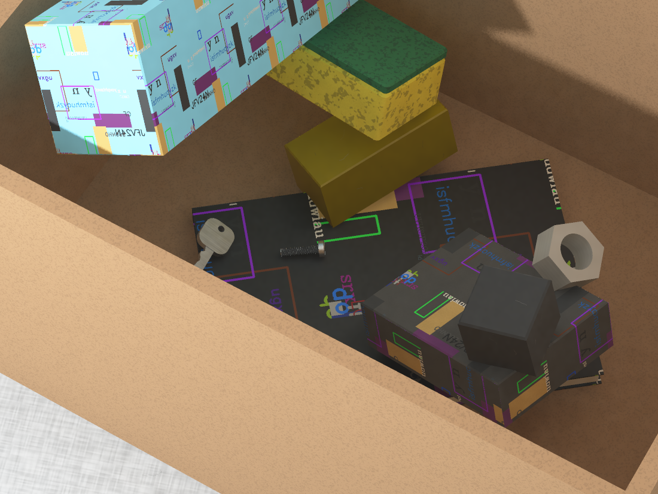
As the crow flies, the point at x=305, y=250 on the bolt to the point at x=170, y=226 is 8 cm.
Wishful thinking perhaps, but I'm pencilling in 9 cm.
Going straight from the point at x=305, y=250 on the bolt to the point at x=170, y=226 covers 8 cm.
